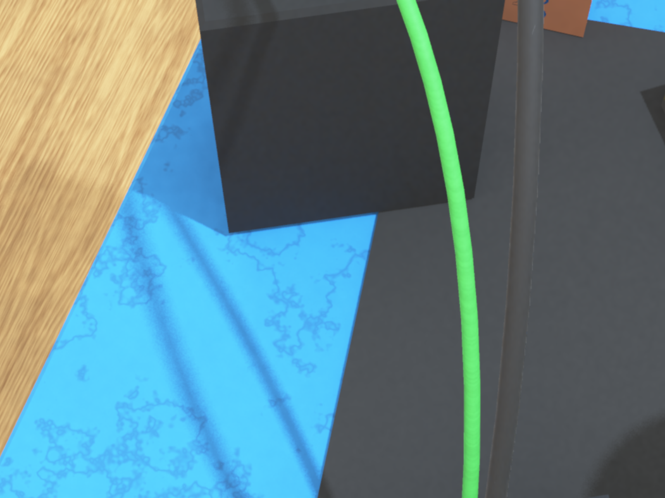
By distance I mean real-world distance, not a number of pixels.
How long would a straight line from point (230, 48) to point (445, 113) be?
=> 108 millimeters.
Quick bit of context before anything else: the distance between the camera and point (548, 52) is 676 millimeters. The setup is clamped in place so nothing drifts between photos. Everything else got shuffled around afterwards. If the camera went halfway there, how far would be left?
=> 338 millimeters.
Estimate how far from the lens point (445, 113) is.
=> 438 millimeters.
